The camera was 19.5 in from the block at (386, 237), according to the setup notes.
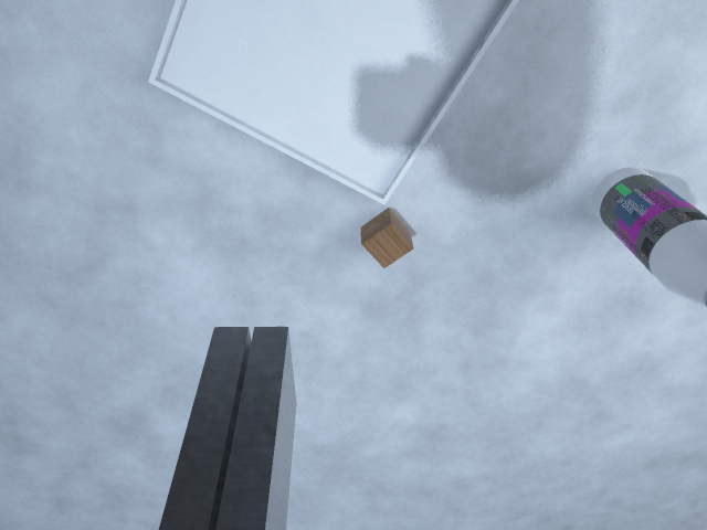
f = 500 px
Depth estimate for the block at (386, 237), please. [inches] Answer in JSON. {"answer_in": 19.5}
